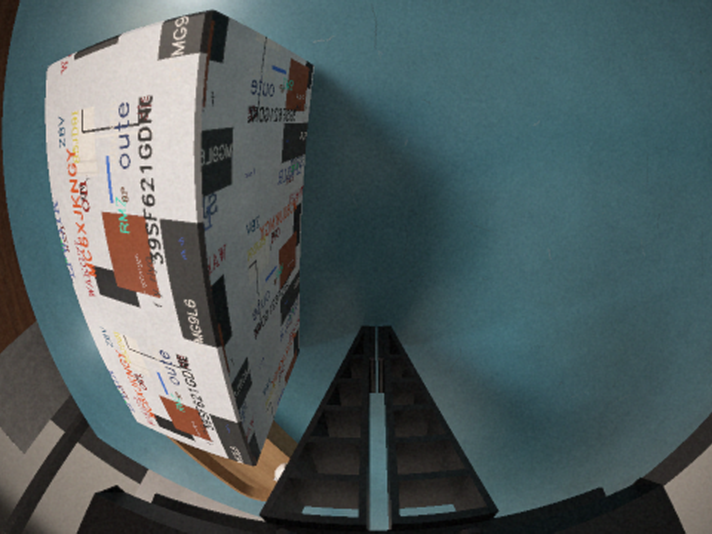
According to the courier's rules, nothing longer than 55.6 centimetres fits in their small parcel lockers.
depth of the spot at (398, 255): 10.7 centimetres
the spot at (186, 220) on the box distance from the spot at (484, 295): 10.1 centimetres
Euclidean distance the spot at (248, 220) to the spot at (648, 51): 14.5 centimetres
